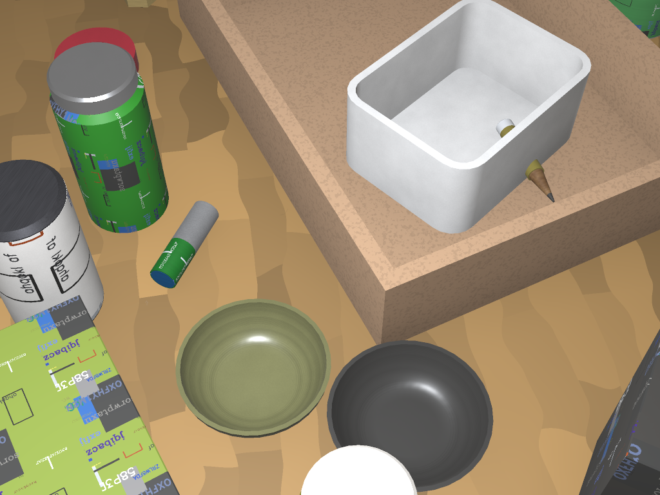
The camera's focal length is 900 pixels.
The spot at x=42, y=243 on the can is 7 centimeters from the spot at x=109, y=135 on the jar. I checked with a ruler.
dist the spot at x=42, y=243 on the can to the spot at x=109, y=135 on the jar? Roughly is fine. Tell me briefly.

7 centimeters

